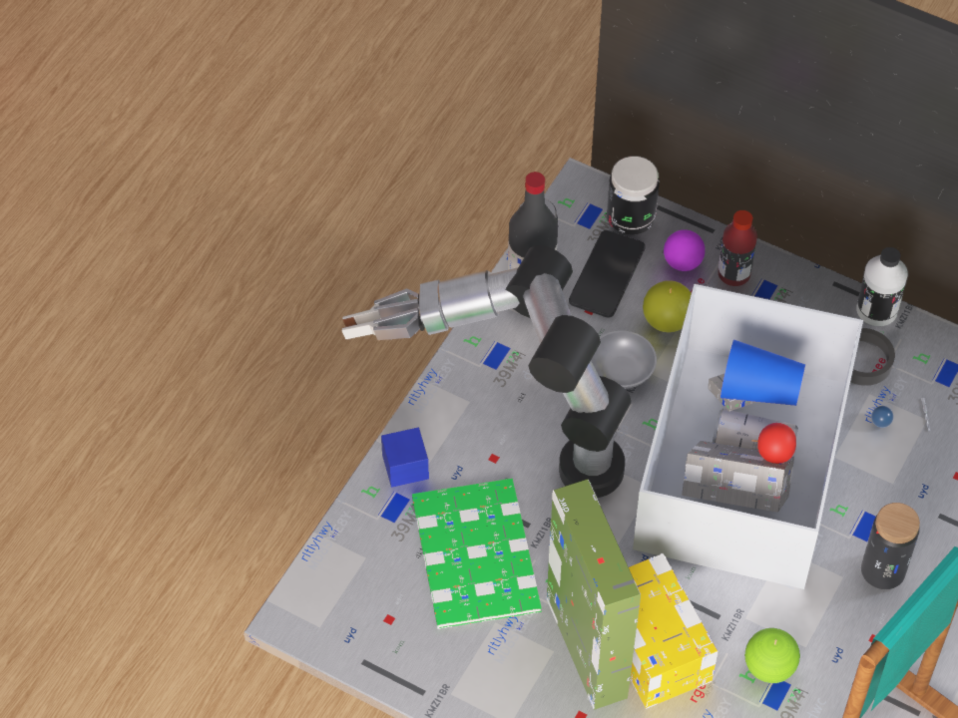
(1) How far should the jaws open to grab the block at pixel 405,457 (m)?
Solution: 0.06
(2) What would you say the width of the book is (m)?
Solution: 0.15
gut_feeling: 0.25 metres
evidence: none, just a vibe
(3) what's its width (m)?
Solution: 0.15
